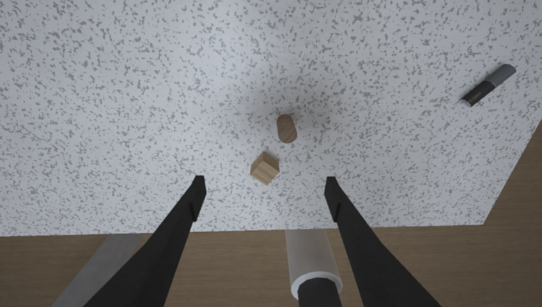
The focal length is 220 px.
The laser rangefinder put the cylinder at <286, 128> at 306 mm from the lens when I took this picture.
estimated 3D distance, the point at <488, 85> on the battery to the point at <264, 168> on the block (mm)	355
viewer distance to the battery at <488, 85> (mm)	325
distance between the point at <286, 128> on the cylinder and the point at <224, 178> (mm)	169
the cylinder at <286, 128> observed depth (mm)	306
